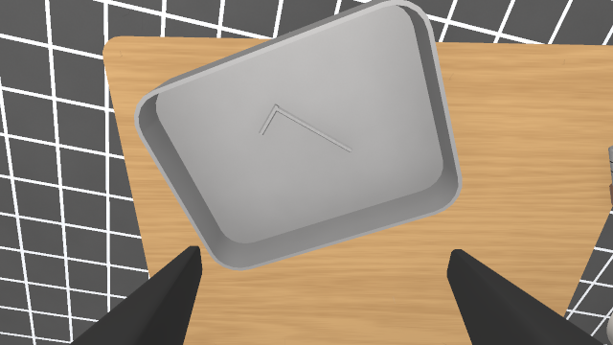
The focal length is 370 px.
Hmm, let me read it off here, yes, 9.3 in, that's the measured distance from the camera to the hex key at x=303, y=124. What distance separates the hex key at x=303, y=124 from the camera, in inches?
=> 9.3 in
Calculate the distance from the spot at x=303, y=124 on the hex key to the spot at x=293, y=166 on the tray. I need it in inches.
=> ~1.2 in
